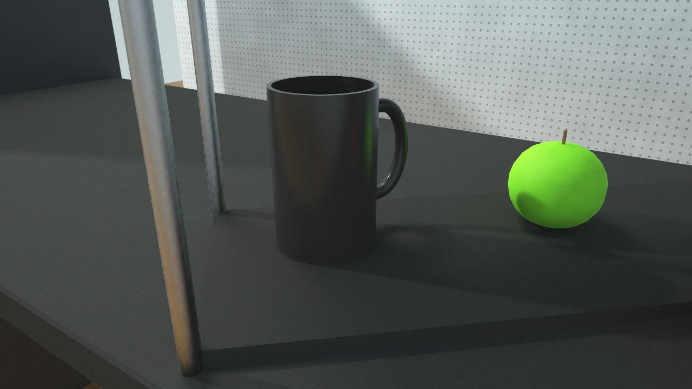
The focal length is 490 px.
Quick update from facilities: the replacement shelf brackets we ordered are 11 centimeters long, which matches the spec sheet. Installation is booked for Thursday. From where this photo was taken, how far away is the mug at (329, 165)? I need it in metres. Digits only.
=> 0.298
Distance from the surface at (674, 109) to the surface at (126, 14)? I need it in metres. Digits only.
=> 0.744
